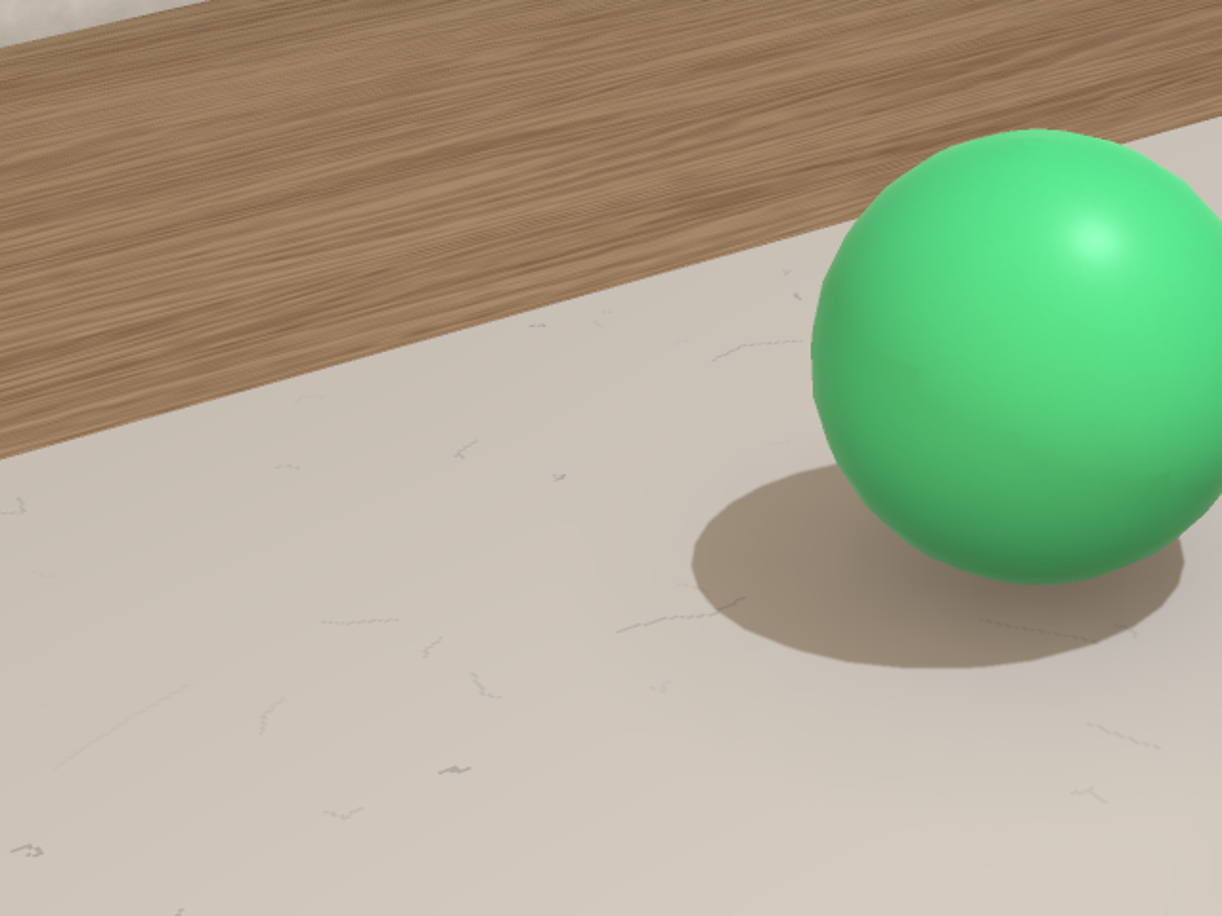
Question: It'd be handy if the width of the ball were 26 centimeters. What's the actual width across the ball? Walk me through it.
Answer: Depth ≈ 31.0 cm
Edges: (878, 196), (1198, 516)
Span in the image = √((1198 - 878)² + (516 - 196)²) = 453 px
Focal length ≈ 2550 px
Physical span = depth · span in the image / focal length = 31.0 · 453 / 2550 = 5.5 cm
